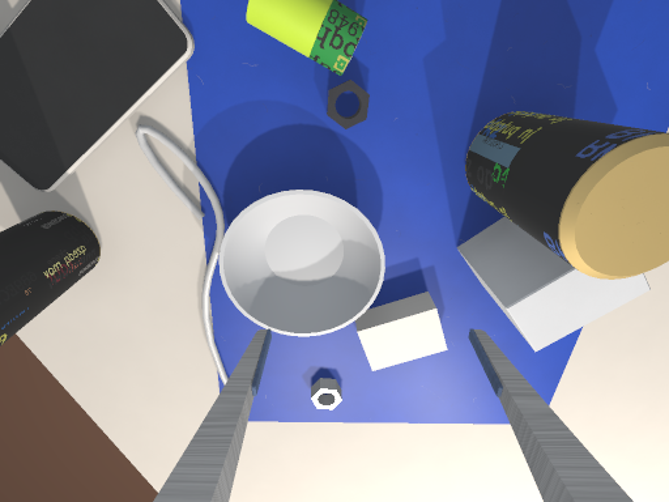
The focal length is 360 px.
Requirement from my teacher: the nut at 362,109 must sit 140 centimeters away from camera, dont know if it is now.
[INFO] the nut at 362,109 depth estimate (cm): 23.3
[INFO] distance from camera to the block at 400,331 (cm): 29.5
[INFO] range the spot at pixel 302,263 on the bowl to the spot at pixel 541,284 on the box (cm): 16.6
